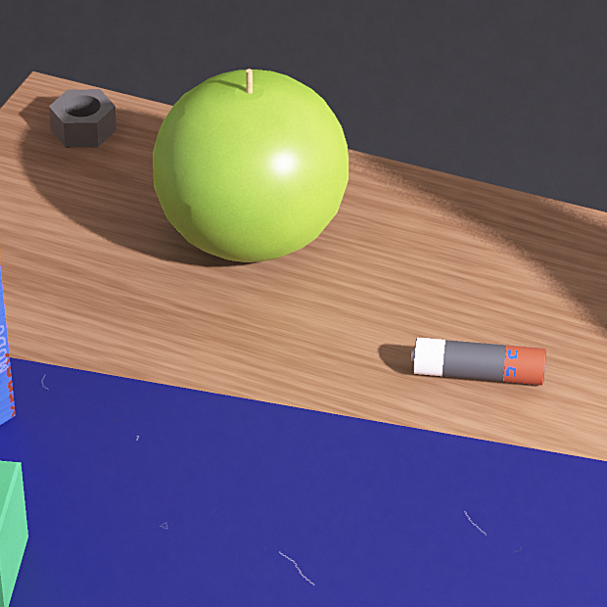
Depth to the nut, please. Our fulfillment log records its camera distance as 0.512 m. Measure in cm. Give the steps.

Distance from the camera ≈ 51.2 cm (given)
So the depth is 51.2 cm.
